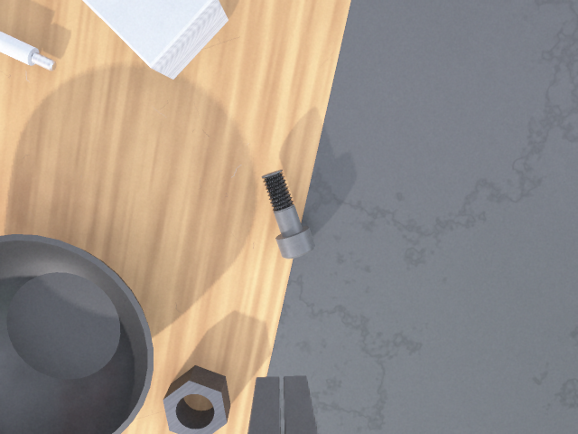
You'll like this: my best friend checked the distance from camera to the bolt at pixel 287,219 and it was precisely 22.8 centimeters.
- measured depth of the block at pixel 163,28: 18.8 centimeters.
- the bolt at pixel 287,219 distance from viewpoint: 22.8 centimeters.
